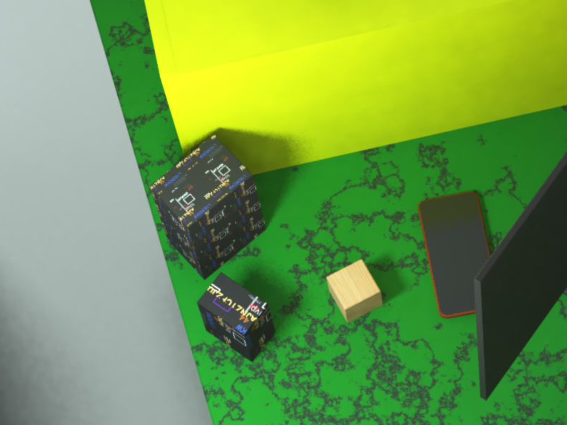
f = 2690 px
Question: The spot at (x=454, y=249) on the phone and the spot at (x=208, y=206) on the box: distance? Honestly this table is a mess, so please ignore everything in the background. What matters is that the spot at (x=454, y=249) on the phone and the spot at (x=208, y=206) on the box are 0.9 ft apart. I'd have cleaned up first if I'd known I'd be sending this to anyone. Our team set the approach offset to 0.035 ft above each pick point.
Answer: Using the given value, 0.9 ft.

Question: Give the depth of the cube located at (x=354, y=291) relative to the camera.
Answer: That's 8.9 ft.

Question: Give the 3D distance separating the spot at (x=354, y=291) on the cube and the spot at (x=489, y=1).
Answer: Straight line: 1.1 ft.

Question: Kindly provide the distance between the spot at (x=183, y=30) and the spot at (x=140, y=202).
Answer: 2.9 ft

